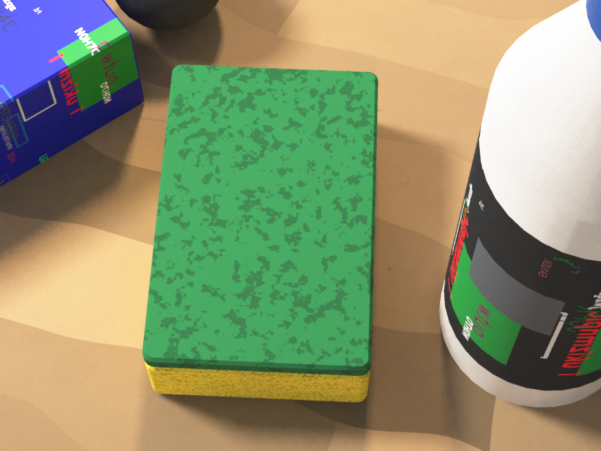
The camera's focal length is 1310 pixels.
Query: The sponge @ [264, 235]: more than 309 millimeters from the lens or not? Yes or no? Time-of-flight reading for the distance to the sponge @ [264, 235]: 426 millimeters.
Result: yes
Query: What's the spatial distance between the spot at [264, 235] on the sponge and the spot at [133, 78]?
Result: approx. 86 millimeters
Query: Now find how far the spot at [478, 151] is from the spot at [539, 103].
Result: approx. 41 millimeters
